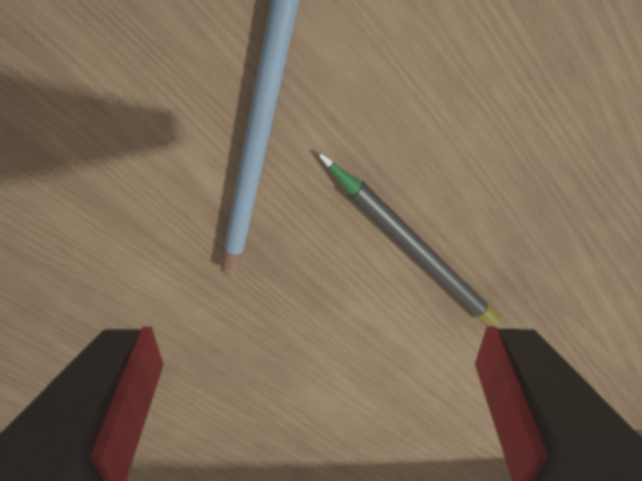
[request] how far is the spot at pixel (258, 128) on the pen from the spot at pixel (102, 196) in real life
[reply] 7.5 cm.
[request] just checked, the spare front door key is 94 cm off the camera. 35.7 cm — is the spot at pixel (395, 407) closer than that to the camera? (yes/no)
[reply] Yes.
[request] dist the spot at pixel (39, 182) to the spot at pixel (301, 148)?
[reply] 10.5 cm.
